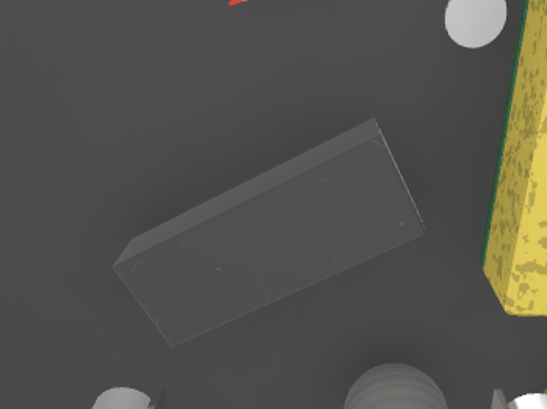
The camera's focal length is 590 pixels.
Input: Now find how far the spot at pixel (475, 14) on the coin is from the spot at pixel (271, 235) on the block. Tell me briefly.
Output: Looks like 99 mm.
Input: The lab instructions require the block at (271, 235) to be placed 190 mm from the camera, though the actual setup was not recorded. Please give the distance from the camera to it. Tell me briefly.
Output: 205 mm from the camera.
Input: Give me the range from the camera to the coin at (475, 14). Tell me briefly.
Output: Around 198 mm.
